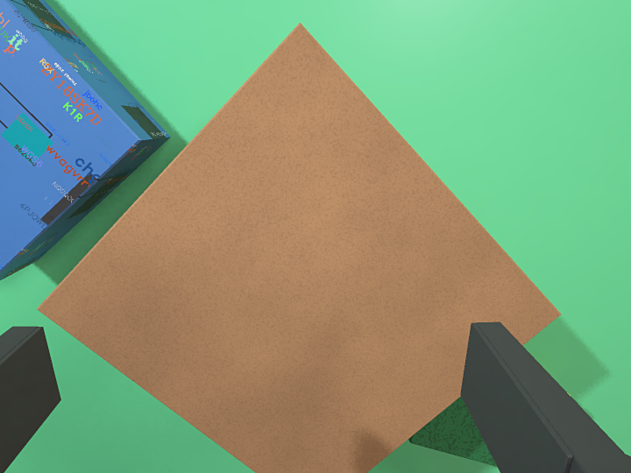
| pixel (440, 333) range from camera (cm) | 18 |
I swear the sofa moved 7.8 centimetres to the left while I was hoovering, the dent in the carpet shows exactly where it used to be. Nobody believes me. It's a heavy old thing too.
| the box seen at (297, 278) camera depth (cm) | 17 |
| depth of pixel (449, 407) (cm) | 23.9 |
